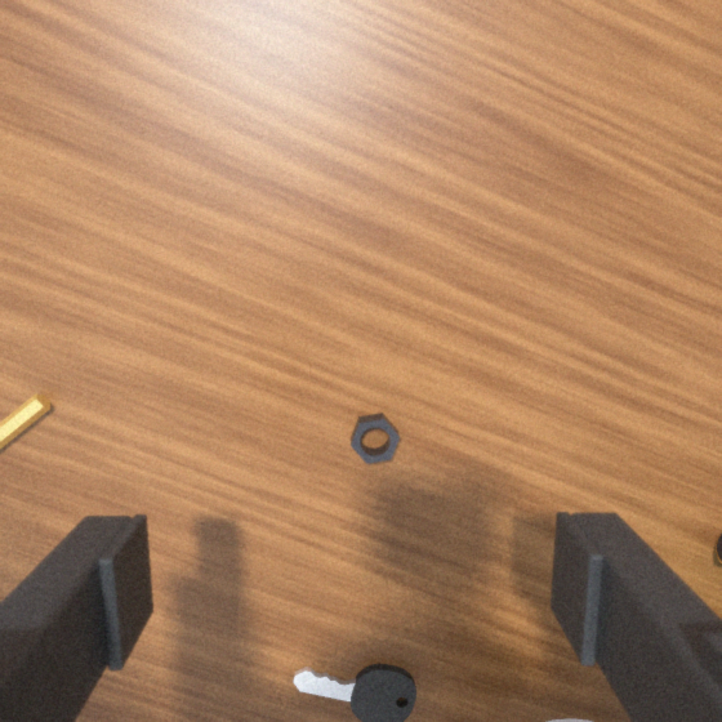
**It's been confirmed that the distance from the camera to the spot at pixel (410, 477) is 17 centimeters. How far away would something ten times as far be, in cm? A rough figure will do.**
170 centimeters

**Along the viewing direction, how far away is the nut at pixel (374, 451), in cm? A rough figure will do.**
about 16 centimeters

